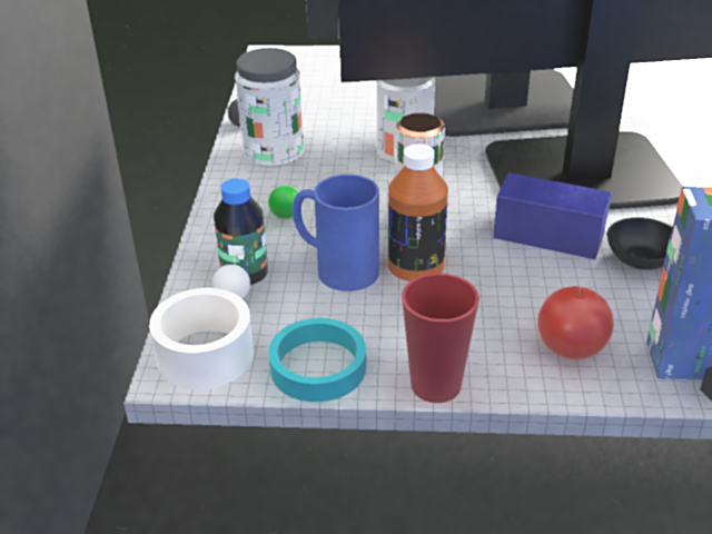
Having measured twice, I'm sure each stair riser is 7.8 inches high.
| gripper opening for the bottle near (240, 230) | 2 inches |
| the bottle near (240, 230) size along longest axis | 3.9 inches |
